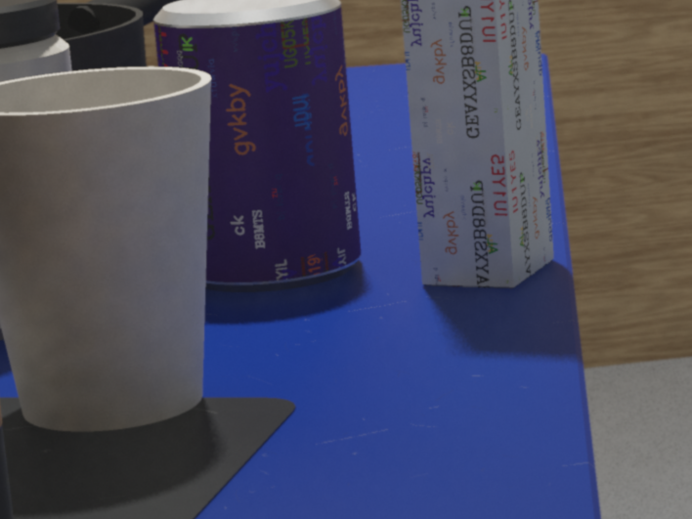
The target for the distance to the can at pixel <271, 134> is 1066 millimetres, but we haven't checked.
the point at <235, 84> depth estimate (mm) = 892
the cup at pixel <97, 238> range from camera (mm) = 726
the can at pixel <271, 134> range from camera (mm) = 896
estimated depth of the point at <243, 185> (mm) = 901
